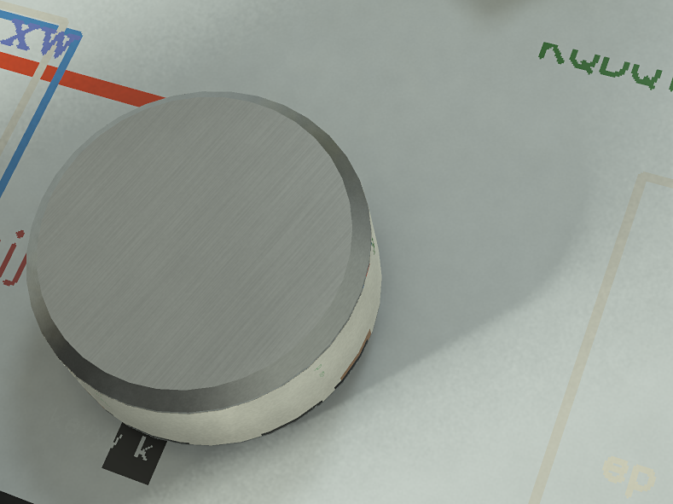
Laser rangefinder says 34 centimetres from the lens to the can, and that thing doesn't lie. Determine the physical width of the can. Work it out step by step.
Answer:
Depth = 34.0 cm (as stated)
Edges: (37, 320), (371, 220)
Span in pixels = √((371 - 37)² + (320 - 220)²) = 349 px
Focal length ≈ 1420 px
True span = depth × span in pixels / focal length = 34.0 × 349 / 1420 = 8.4 cm
